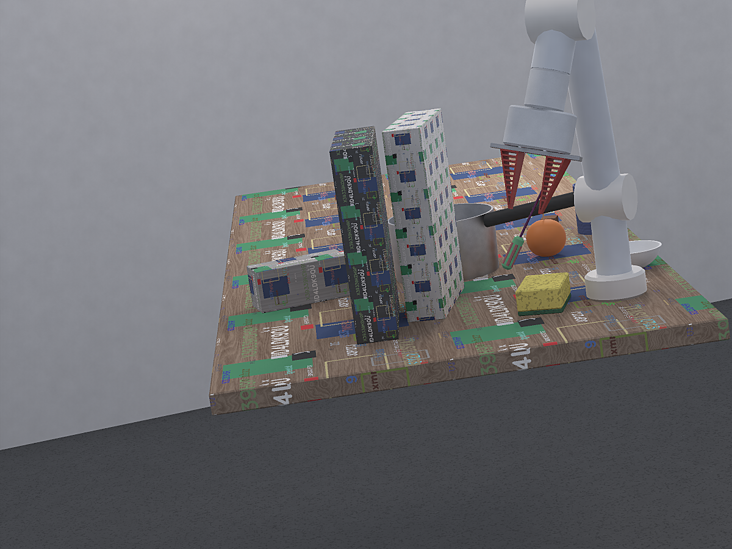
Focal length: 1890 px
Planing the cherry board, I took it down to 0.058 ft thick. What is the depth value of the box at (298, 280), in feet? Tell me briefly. The range from the camera to the box at (298, 280) is 9.5 ft.
